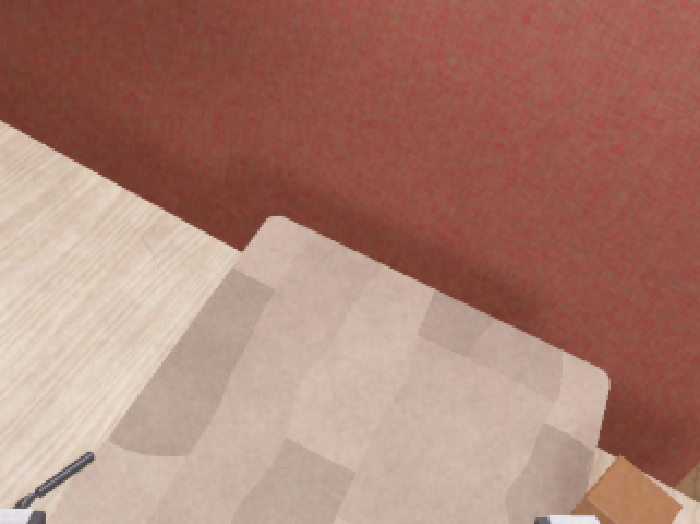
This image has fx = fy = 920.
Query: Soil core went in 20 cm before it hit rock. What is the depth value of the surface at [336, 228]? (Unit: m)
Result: around 0.835 m
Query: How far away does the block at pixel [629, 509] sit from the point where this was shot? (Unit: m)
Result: around 0.472 m
